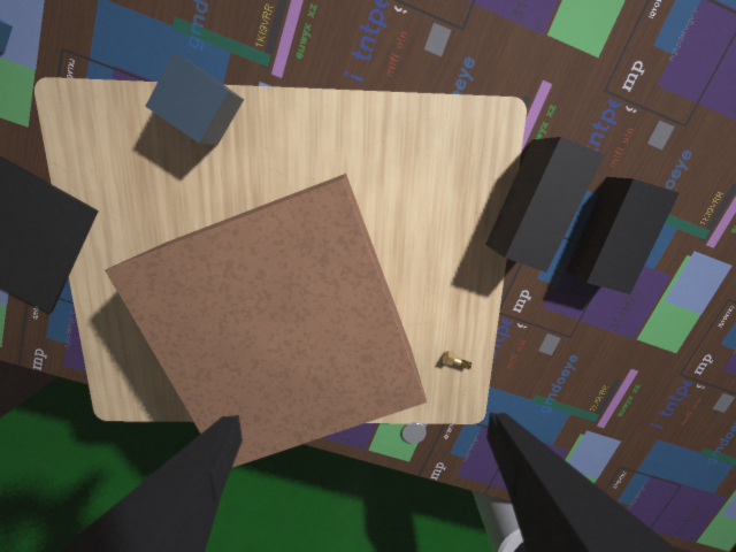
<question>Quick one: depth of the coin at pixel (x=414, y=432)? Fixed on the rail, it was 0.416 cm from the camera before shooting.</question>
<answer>It looks closer to 0.416m, so I'd double-check that 0.416 cm.</answer>
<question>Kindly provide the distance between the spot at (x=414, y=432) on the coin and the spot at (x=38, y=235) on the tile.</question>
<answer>0.393m</answer>
